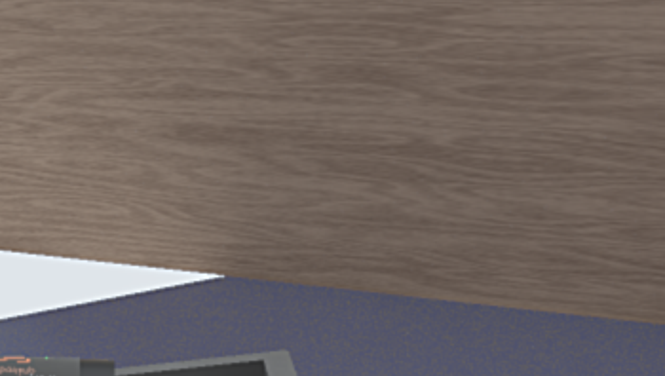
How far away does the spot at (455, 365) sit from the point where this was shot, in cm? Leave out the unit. 464.1
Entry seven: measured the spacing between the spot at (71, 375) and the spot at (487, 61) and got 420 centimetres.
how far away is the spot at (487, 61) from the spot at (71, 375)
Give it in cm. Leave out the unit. 420
